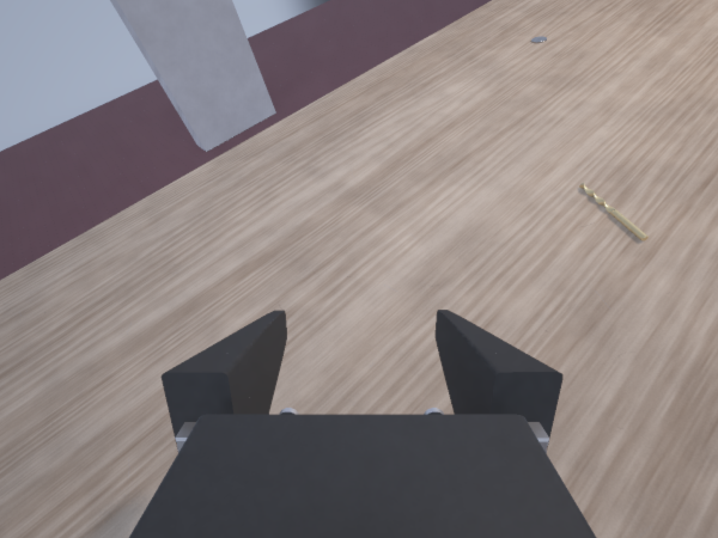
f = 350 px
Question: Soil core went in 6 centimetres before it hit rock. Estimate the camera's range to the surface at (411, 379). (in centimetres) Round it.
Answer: roughly 22 centimetres

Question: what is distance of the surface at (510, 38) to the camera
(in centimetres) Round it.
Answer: roughly 52 centimetres

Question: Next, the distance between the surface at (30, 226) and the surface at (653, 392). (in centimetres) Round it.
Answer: roughly 293 centimetres

